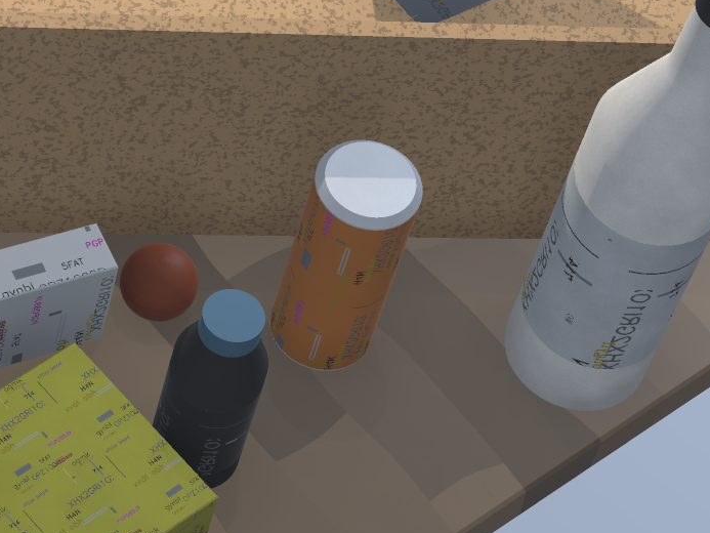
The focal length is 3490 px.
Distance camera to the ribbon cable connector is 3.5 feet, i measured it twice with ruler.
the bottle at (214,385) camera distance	5.4 feet
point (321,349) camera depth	5.8 feet
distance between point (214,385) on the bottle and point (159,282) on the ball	0.4 feet
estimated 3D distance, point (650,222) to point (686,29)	0.4 feet
